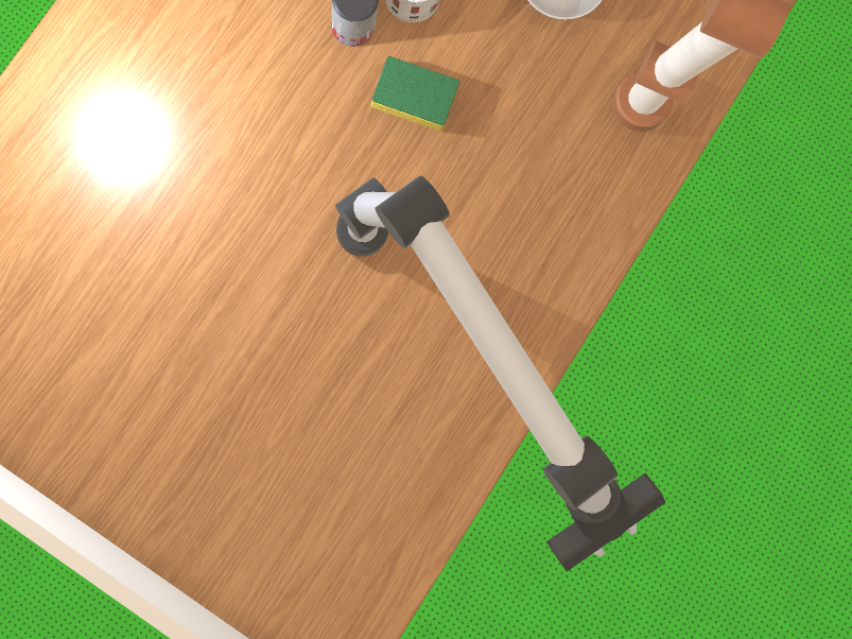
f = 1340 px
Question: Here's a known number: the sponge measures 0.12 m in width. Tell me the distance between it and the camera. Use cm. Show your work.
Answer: True span ≈ 12.0 cm (as stated)
Opposite edges: (379, 81), (450, 105)
Span in pixels = √((450 - 379)² + (105 - 81)²) = 75 px
Distance from the camera = focal length · true span / span in pixels = 1340 · 12.0 / 75 = 214.4 cm
